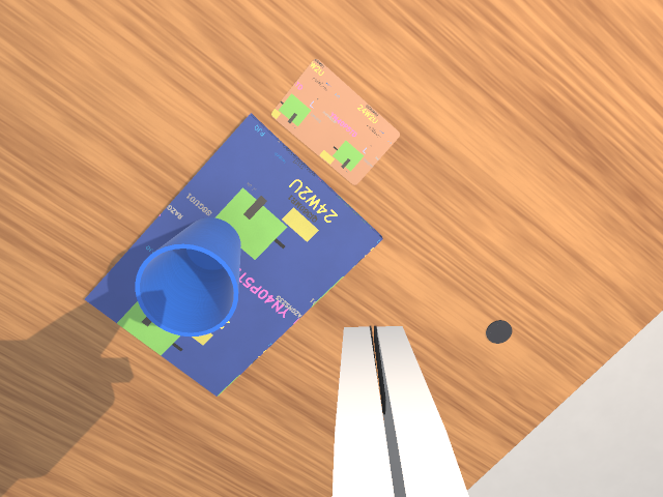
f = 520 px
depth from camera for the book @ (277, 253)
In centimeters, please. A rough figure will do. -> 42 centimetres, roughly.
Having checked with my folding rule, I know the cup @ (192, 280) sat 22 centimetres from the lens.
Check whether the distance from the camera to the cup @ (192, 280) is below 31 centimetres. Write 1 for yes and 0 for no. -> 1
